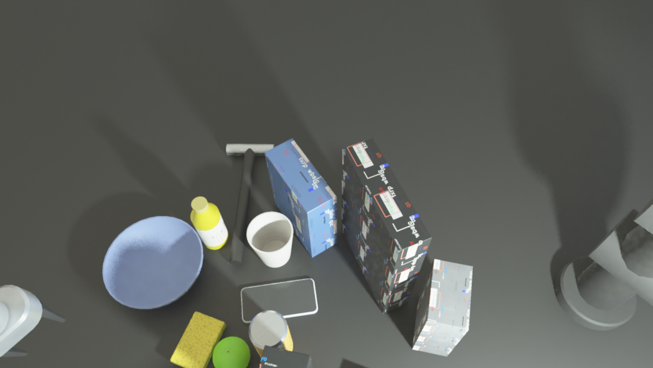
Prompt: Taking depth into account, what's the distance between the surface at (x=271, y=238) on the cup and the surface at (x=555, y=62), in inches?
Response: Approximately 35.1 inches.

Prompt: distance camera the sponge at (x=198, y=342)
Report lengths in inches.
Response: Approximately 35.8 inches.

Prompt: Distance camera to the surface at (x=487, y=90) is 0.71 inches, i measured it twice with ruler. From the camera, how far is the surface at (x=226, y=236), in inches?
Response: Approximately 40.7 inches.

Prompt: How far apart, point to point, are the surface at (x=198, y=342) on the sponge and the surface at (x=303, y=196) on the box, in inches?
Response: Approximately 13.2 inches.

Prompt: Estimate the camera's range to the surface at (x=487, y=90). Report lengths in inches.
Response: It looks closer to 49.5 inches, so I'd double-check that 0.71 inches.

